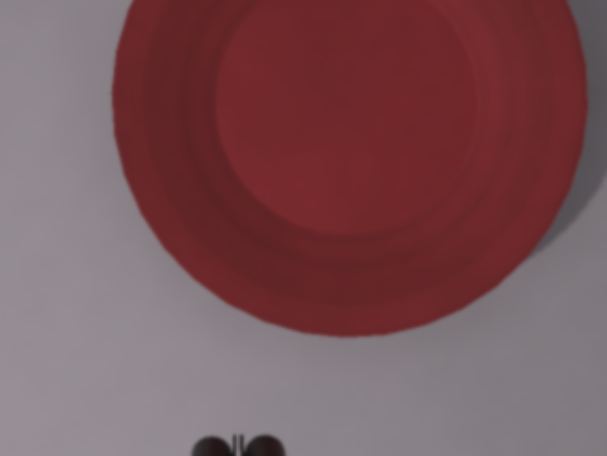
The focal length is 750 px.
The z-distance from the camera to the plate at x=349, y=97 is 37 cm.
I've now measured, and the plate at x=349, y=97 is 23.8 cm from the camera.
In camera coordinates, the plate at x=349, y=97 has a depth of 23.8 cm.
